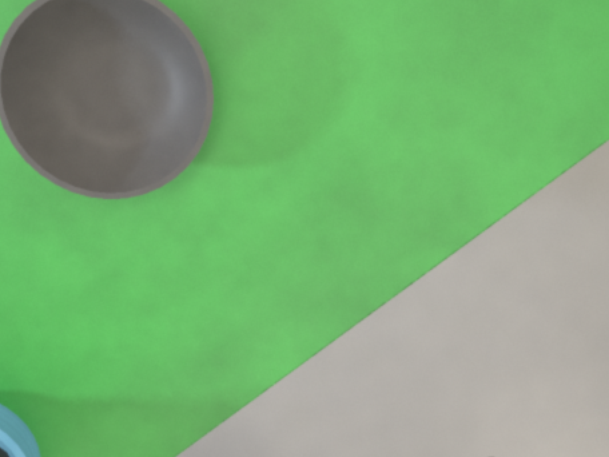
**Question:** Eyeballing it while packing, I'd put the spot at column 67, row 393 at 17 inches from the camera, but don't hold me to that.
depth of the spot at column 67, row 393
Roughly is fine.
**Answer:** 15 inches

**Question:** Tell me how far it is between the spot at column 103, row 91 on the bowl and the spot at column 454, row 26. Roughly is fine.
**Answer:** 7 inches

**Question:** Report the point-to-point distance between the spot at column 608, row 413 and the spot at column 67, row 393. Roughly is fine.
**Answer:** 54 inches

